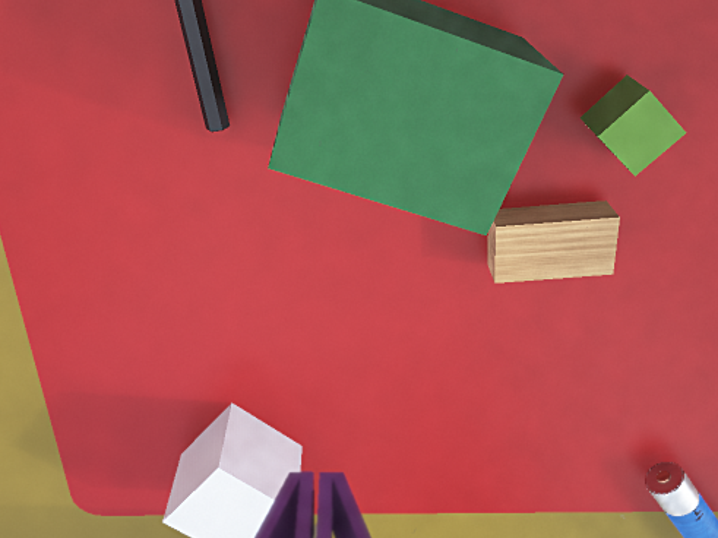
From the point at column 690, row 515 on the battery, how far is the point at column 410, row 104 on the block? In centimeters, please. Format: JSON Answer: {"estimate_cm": 25.1}
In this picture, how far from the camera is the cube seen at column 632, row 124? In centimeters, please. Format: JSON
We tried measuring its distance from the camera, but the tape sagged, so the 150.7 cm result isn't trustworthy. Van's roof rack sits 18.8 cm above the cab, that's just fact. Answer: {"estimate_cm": 23.7}
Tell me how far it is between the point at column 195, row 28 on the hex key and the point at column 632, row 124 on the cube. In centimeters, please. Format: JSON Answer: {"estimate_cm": 14.7}
